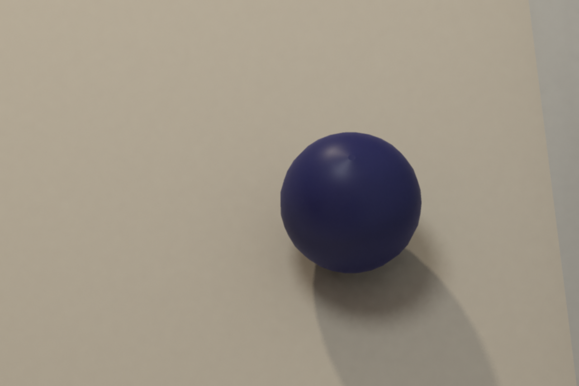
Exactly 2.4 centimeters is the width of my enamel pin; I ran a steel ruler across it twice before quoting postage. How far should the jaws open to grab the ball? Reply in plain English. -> Maybe 4.7 centimeters.
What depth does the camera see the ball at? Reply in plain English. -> I'd say 49 centimeters.
